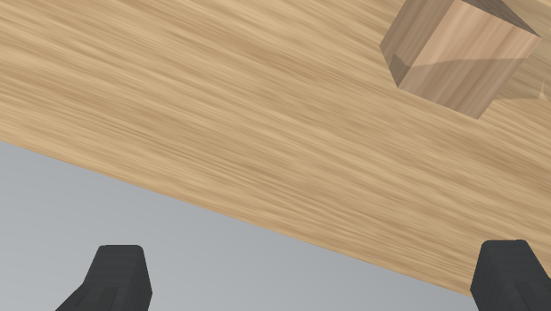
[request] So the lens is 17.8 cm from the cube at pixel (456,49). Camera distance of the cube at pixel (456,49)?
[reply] 17.8 cm.
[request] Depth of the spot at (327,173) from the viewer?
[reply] 26 cm.
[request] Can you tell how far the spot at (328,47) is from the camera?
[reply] 21.7 cm.
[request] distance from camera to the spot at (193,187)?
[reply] 26.3 cm.
